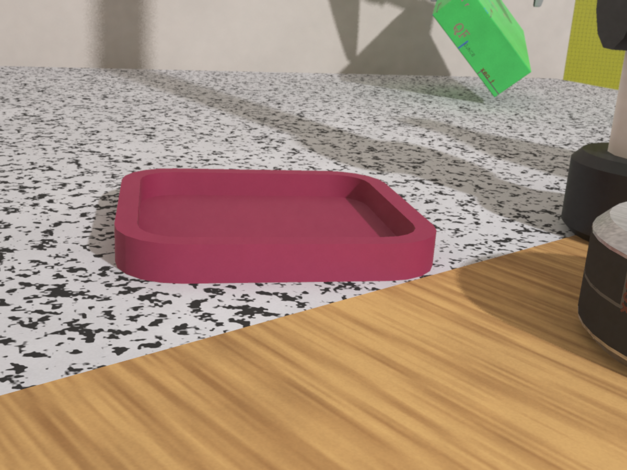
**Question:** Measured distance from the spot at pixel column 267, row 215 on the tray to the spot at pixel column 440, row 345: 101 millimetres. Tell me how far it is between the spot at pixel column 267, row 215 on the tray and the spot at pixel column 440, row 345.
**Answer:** 101 millimetres

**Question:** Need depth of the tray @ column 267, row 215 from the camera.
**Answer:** 261 millimetres

